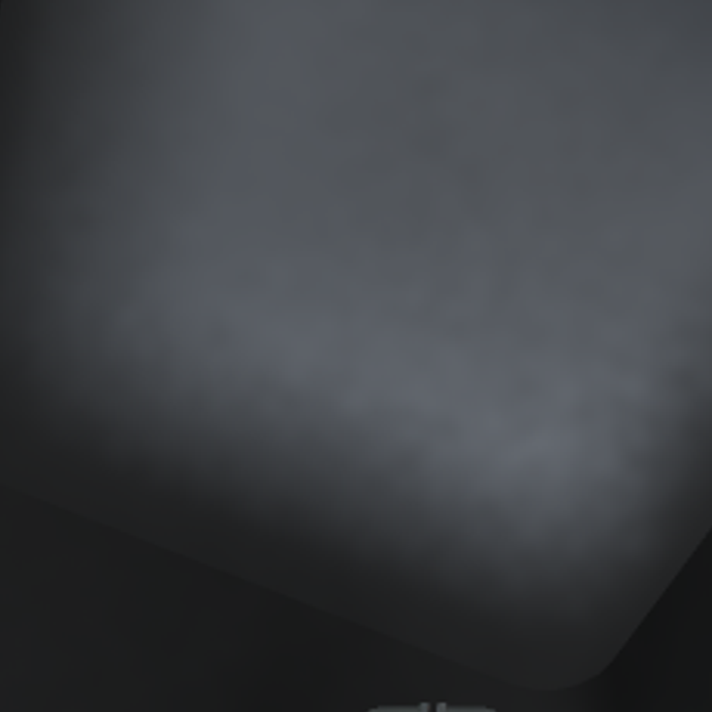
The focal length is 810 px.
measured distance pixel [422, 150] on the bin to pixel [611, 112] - 43mm
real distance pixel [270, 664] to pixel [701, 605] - 116mm
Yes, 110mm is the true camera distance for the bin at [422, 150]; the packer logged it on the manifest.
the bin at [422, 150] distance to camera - 110mm
